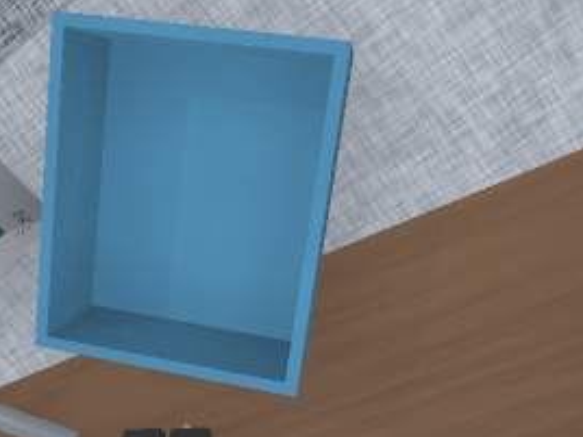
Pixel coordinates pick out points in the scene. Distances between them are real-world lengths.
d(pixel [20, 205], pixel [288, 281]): 120 millimetres
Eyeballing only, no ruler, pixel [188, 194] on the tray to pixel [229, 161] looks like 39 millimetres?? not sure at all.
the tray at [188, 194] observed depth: 287 millimetres
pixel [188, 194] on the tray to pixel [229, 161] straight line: 23 millimetres
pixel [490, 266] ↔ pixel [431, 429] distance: 76 millimetres
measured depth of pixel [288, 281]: 288 millimetres
